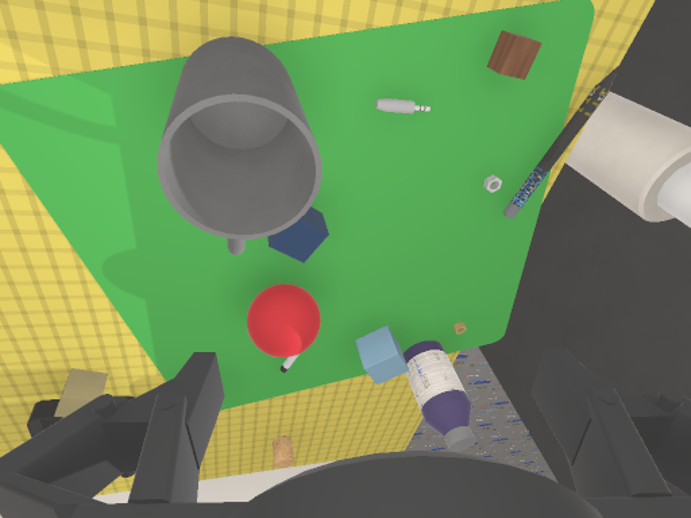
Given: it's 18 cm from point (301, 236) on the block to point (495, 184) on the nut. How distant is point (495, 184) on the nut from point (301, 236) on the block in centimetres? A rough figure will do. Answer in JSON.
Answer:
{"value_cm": 18}
